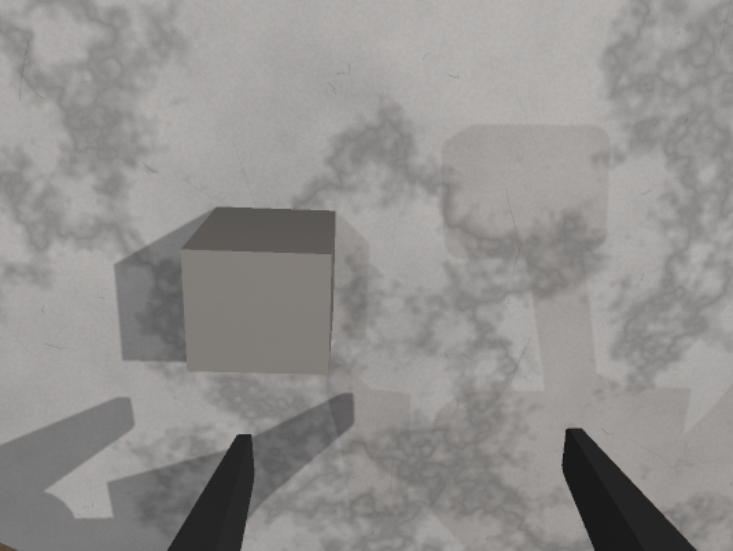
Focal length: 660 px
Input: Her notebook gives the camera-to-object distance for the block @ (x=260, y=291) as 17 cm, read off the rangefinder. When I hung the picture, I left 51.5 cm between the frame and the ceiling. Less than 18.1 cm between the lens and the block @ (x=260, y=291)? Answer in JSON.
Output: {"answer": true}
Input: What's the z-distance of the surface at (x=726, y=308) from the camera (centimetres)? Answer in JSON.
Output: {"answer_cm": 22.5}
